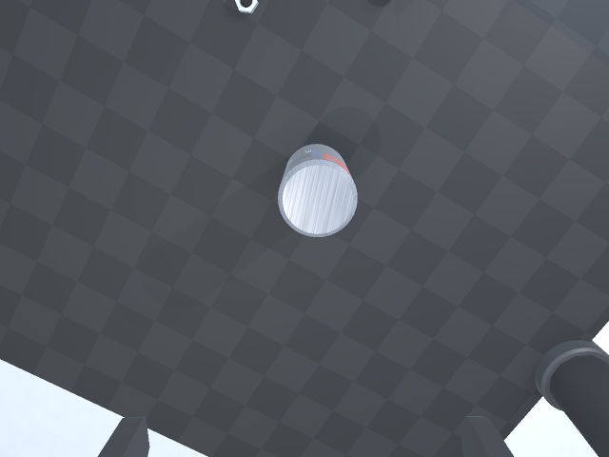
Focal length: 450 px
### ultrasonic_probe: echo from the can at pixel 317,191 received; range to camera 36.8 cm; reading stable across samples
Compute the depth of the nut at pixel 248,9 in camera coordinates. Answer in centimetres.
43.1 cm

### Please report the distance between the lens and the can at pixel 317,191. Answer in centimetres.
36.8 cm

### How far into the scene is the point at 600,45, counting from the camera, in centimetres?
44.6 cm

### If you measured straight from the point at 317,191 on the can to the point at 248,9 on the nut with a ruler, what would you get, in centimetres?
20.1 cm

